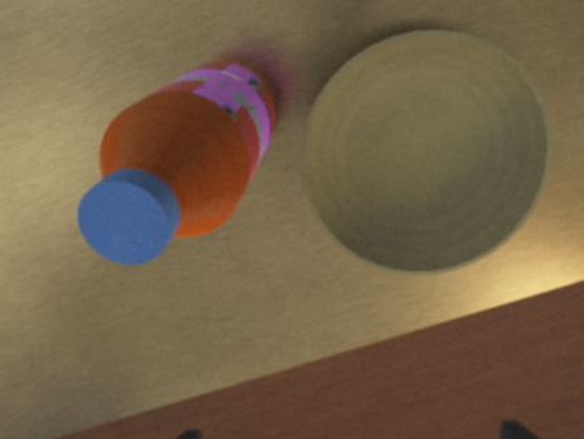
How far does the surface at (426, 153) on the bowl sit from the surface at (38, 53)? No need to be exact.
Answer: 0.25 m
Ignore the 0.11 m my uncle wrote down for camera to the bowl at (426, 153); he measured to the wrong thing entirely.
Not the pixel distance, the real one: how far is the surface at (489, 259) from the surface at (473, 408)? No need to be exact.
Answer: 1.21 m
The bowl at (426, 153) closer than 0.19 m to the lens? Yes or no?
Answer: no
